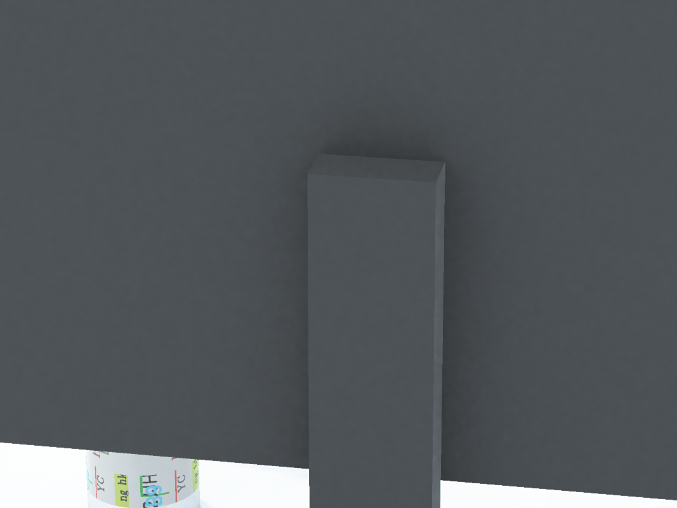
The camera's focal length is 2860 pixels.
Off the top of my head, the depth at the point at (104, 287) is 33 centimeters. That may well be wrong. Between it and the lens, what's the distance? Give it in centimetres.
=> 128
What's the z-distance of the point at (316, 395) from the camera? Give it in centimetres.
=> 125
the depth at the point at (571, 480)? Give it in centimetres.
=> 127
